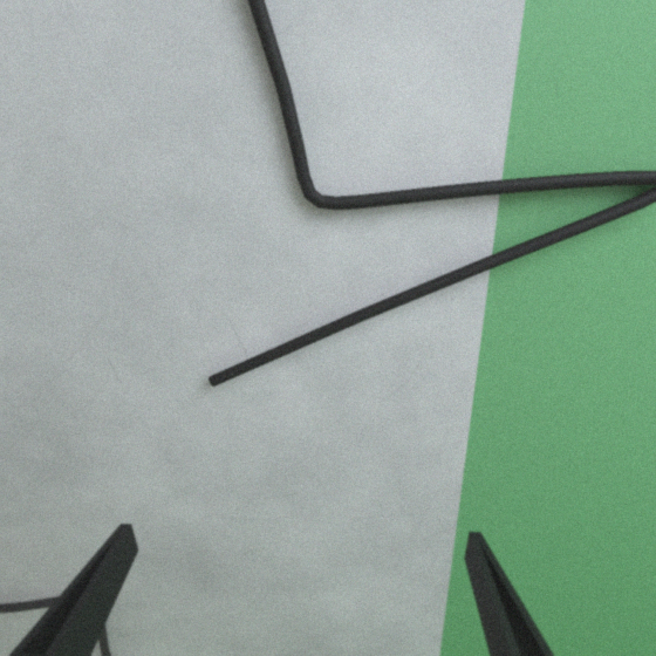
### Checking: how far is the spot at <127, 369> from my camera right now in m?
Somewhere near 0.179 m.

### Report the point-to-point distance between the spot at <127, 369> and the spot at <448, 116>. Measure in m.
Around 0.157 m, point to point.

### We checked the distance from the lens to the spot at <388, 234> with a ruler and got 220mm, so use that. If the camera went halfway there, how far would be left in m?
It works out to 0.11 m.

